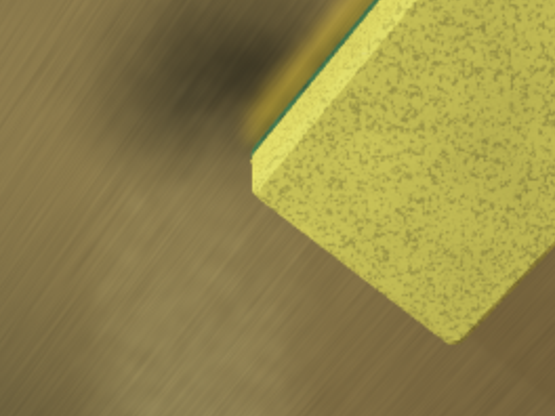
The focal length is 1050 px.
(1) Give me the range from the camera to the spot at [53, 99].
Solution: 27.4 cm
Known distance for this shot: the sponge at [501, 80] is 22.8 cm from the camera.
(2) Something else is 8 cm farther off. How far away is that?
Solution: 30.8 cm
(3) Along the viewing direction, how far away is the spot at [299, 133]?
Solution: 23.1 cm
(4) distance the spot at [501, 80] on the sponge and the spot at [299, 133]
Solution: 4.4 cm
